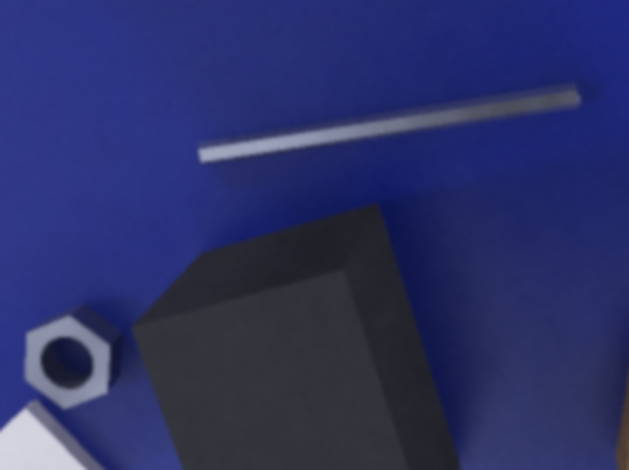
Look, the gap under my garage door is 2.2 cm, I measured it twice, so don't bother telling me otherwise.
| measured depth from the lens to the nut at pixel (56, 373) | 25.2 cm. |
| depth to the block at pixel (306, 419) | 20.2 cm. |
